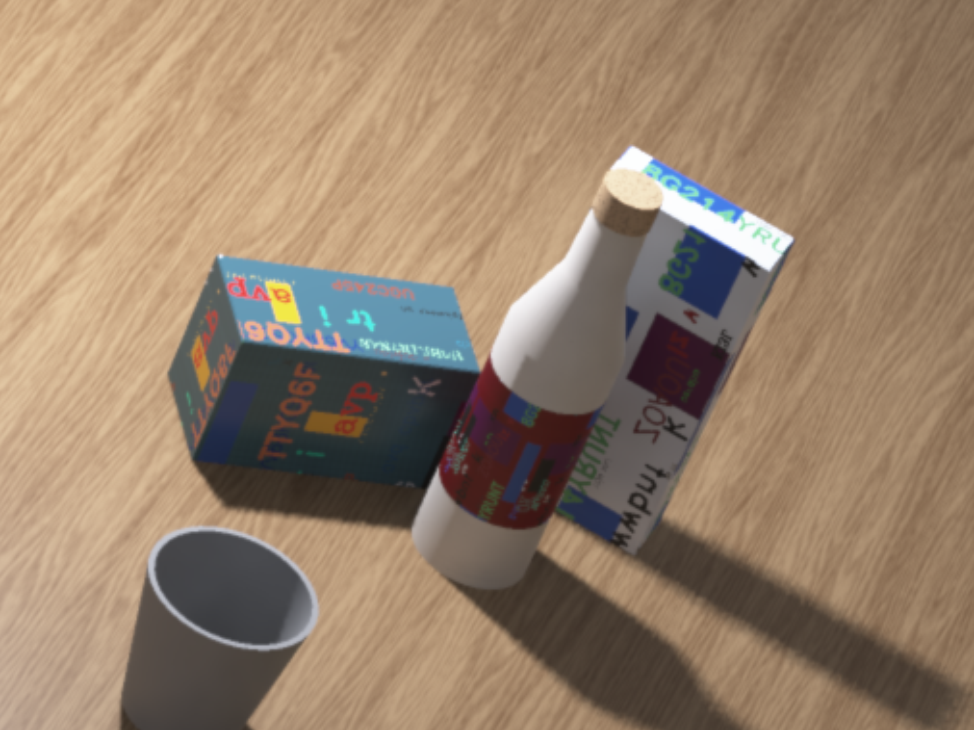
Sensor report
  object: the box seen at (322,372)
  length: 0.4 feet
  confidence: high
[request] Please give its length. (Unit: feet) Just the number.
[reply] 0.4
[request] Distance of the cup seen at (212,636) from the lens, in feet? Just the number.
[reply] 8.8
